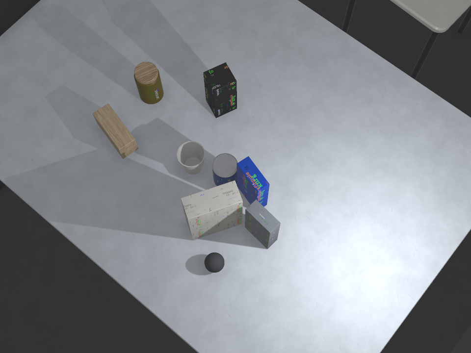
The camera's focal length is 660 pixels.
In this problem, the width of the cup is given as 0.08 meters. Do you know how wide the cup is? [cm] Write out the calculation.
Physical span = 8.0 cm (as stated)
Answer: 8.0 cm
